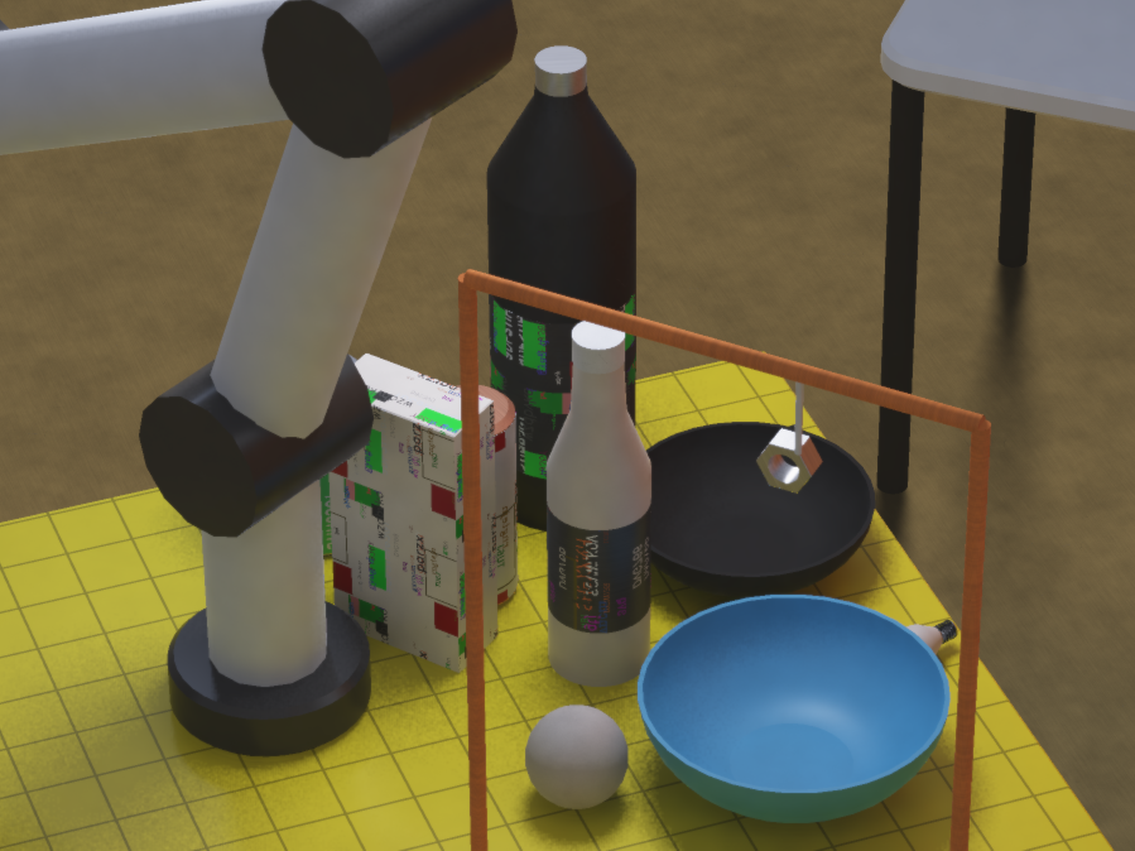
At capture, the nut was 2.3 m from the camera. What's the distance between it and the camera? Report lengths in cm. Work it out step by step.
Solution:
Distance from the camera: about 230.0 cm, as given
No estimate is needed, so the answer is 230.0 cm.
